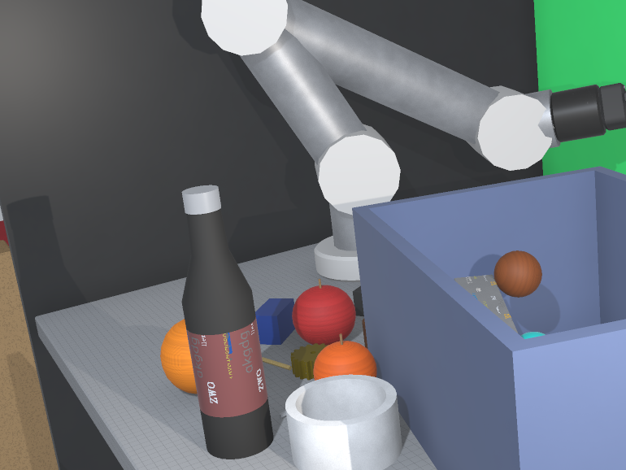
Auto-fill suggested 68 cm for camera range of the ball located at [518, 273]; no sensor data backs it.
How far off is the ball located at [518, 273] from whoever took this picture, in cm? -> 79.5 cm
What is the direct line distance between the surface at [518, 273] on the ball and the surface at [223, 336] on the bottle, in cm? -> 26.8 cm
